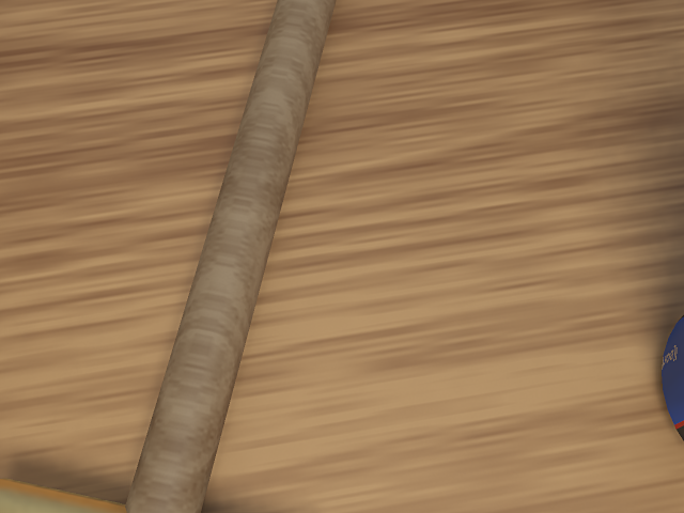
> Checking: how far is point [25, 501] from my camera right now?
256 mm.
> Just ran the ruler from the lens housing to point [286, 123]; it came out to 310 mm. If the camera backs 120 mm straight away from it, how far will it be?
430 mm.
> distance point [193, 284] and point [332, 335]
55 mm.
